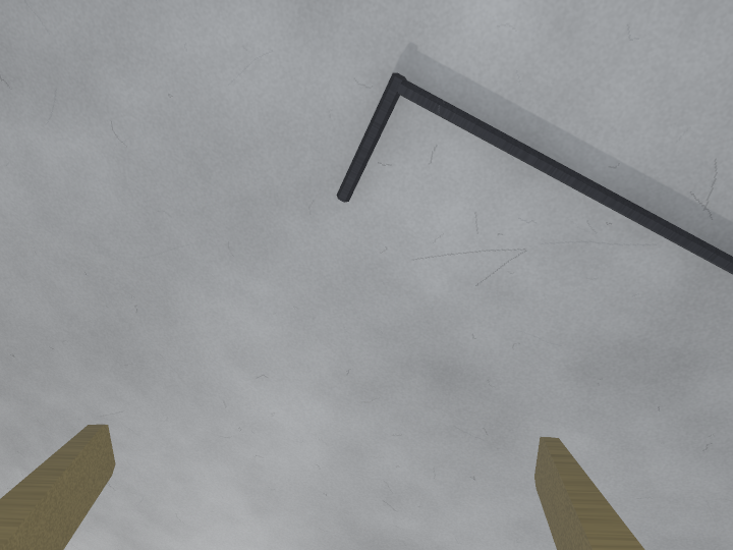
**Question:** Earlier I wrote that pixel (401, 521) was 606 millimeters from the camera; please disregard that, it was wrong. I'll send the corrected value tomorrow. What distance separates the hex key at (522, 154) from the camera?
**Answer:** ~111 millimeters

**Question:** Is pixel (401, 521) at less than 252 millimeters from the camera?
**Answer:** yes

